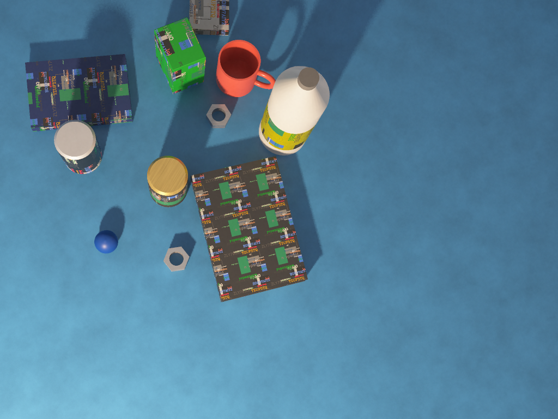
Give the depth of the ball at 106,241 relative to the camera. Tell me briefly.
Its depth is about 1.41 m.
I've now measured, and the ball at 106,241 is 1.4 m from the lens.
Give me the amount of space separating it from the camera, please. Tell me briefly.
Depth: 1.4 m.
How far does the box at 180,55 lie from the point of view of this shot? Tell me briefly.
1.37 m from the camera.
